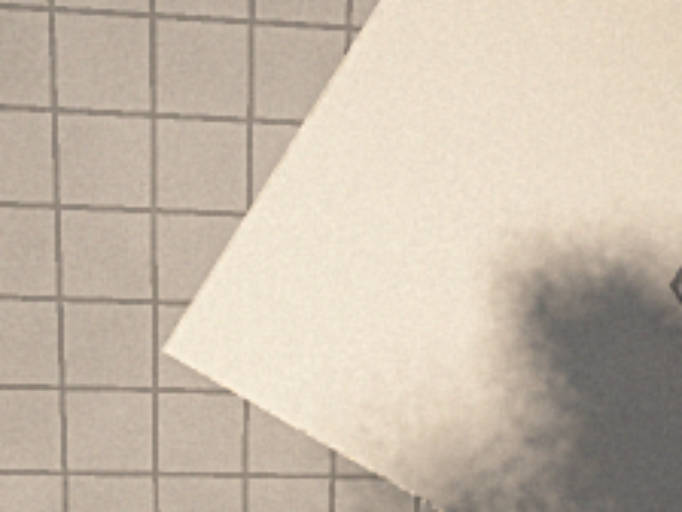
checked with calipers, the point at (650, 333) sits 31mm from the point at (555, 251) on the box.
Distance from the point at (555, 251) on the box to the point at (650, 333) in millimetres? 31mm
